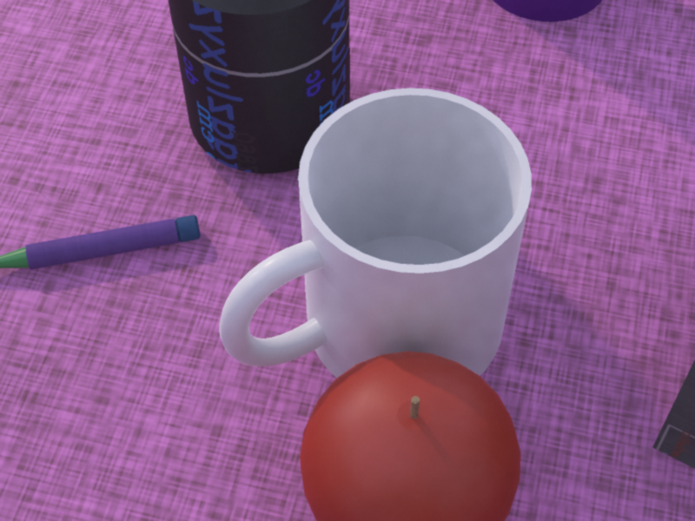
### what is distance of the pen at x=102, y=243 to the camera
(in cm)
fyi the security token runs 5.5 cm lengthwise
47.1 cm.

